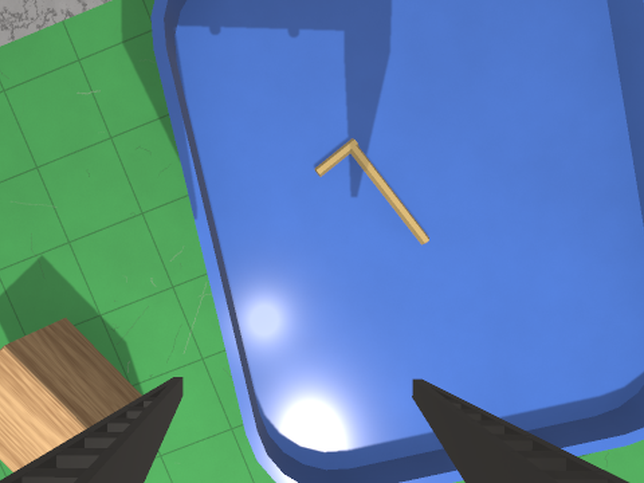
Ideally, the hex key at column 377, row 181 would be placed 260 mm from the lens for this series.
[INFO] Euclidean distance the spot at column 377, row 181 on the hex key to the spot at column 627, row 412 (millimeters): 197
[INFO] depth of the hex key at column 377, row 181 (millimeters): 207
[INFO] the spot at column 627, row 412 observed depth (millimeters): 231
